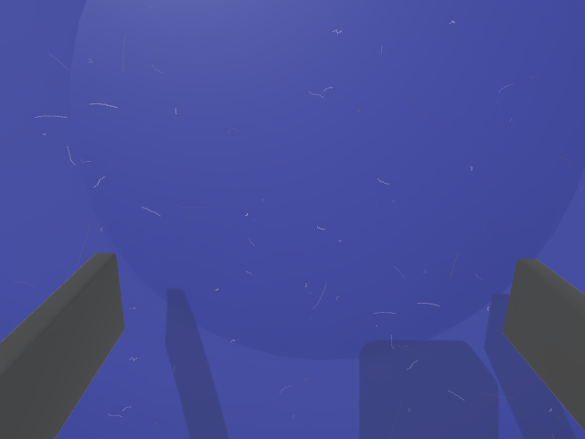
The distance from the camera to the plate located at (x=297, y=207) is 0.131 m.
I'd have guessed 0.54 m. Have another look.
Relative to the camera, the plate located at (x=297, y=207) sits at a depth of 0.131 m.
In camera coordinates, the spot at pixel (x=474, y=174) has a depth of 0.13 m.
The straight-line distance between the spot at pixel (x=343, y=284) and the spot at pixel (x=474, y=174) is 0.052 m.
